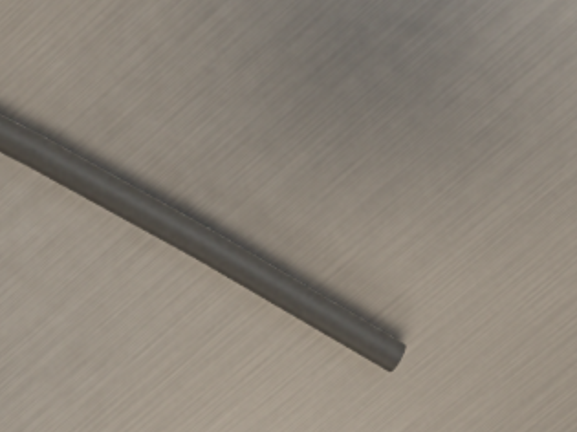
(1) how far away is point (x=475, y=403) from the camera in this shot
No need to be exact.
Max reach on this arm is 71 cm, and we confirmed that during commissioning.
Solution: Point (x=475, y=403) sits about 20 cm away.
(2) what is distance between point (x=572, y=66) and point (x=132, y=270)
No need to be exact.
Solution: Somewhere around 9 cm.
